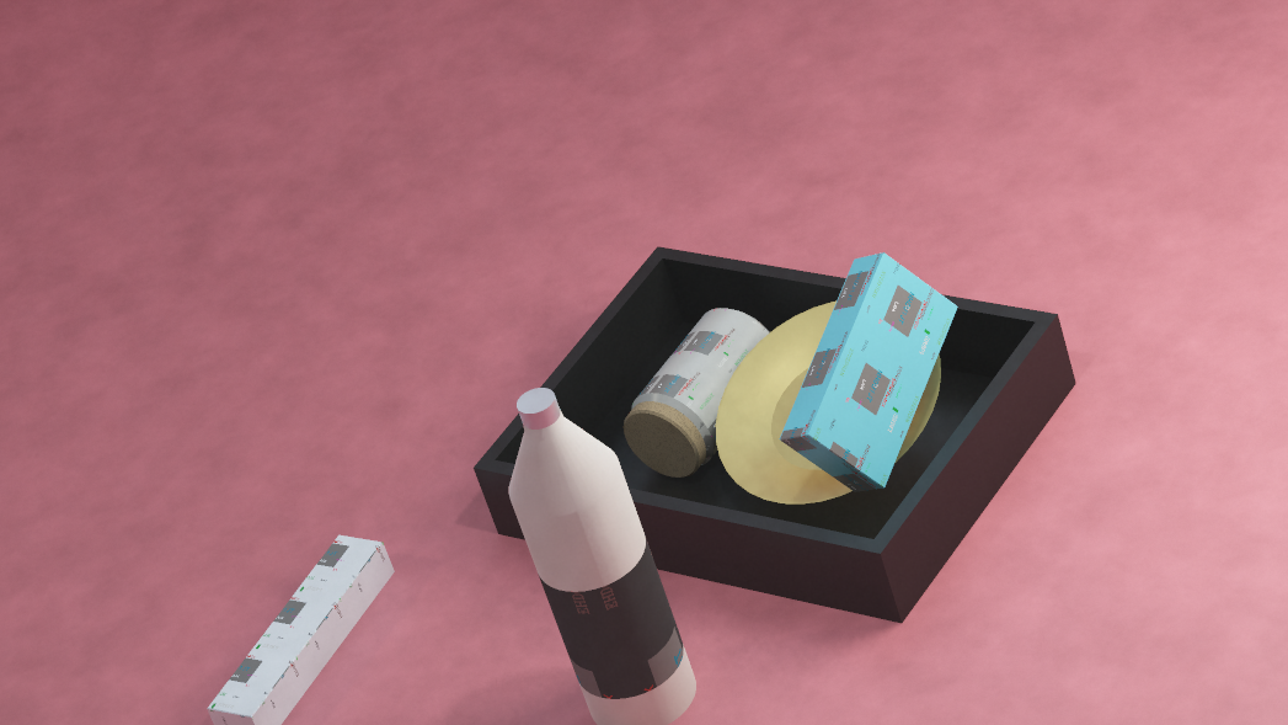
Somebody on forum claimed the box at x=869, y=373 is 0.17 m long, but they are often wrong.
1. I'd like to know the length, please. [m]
~0.18 m
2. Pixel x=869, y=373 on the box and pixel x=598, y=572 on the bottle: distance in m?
~0.31 m
